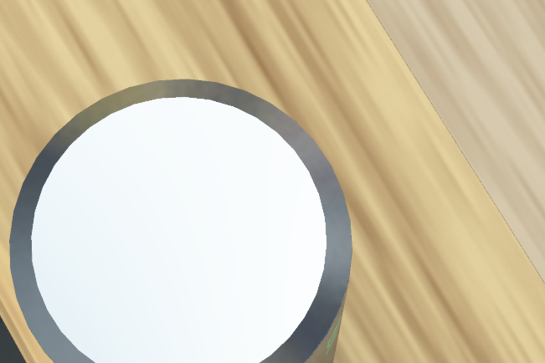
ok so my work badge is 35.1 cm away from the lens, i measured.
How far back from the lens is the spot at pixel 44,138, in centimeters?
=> Depth: 41.3 cm.
